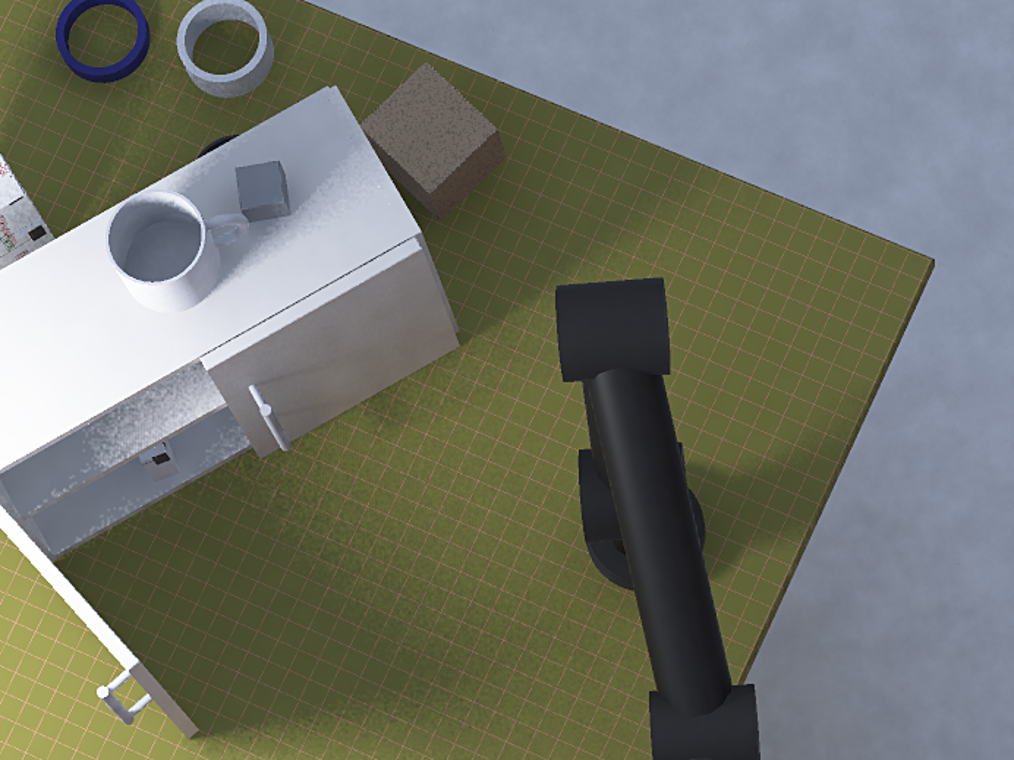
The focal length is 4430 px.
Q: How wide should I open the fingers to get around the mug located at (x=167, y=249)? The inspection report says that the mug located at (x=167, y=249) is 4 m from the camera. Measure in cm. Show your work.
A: Distance from the camera ≈ 400.0 cm (as stated)
Opposite edges: (113, 213), (217, 275)
Size in the image = sqrt((217 - 113)^2 + (275 - 213)^2) = 121 px
Actual size = distance from the camera * size in the image / focal length = 400.0 * 121 / 4430 = 10.9 cm
